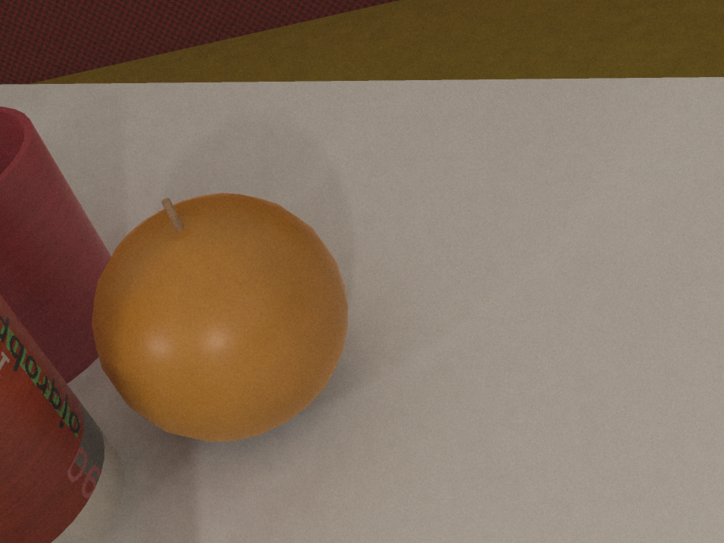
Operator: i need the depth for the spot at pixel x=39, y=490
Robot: 22.7 centimetres.
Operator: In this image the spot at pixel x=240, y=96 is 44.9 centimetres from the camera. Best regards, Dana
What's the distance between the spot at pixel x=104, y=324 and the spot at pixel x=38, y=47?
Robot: 300.4 centimetres.
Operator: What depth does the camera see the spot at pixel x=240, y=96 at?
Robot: 44.9 centimetres.
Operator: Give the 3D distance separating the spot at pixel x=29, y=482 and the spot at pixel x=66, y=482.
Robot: 1.3 centimetres.
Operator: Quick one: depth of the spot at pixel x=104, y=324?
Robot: 23.2 centimetres.
